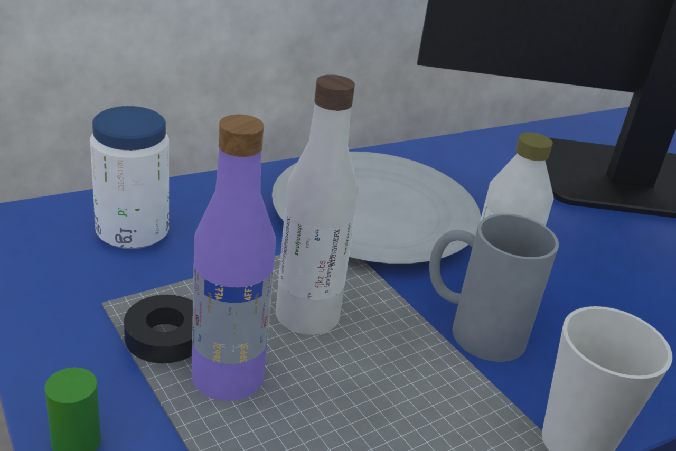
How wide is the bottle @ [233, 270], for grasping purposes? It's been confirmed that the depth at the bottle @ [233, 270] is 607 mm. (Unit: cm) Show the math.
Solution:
Distance = 60.7 cm (given)
Endpoints: (193, 256), (274, 259)
Size in pixels = √((274 − 193)² + (259 − 256)²) = 81 px
Focal length ≈ 800 px
Actual size = distance × size in pixels / focal length = 60.7 × 81 / 800 = 6.1 cm
